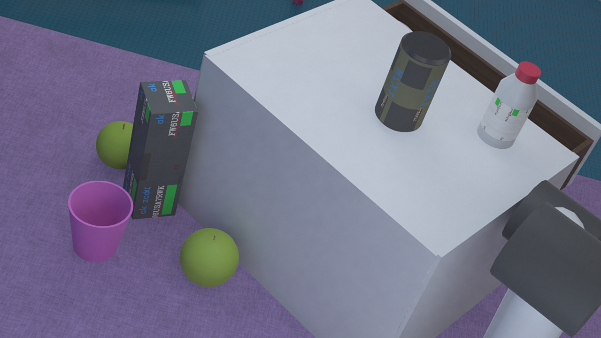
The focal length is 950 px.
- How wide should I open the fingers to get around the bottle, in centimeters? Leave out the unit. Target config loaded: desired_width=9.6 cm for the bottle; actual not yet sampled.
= 5.2
